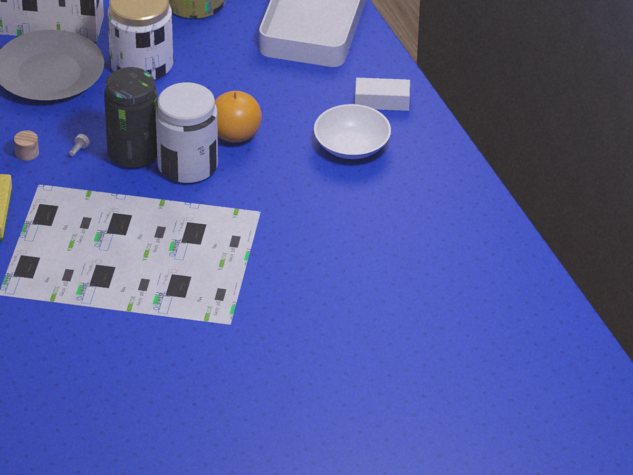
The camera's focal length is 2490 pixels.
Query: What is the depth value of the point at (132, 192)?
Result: roughly 3.27 meters
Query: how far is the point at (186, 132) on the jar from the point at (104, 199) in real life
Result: roughly 0.15 meters
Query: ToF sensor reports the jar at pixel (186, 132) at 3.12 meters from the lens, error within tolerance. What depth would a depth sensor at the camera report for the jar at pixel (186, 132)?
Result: 3.12 meters
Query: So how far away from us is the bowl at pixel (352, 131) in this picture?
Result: roughly 3.26 meters
